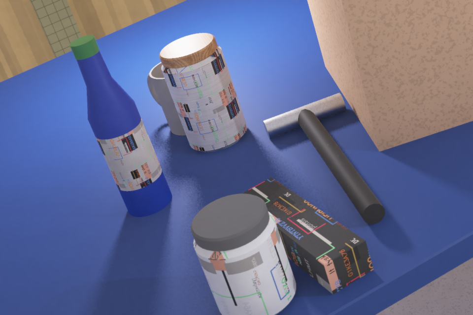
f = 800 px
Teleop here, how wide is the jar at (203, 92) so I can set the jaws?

approximately 3.3 in

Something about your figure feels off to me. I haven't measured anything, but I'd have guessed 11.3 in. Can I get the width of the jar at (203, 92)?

approximately 3.3 in

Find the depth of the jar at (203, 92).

approximately 41.5 in

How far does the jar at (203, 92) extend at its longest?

approximately 6.3 in

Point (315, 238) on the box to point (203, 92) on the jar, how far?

approximately 13.1 in

